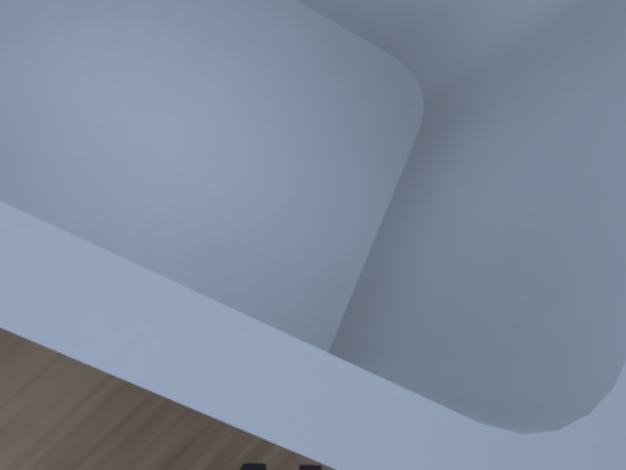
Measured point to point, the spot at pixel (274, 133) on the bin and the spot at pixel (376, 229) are 26 millimetres apart.
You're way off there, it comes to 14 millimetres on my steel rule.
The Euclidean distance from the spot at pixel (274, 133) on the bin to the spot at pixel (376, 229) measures 14 millimetres.
